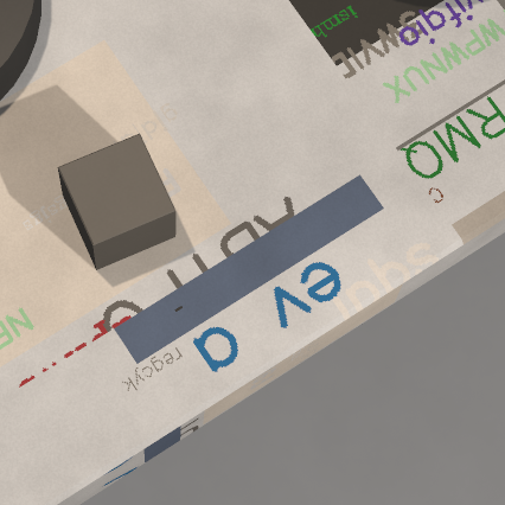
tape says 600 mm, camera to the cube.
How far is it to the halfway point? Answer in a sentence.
Going by the figure you gave, it's 300 mm.
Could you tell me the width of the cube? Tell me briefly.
32 mm wide.
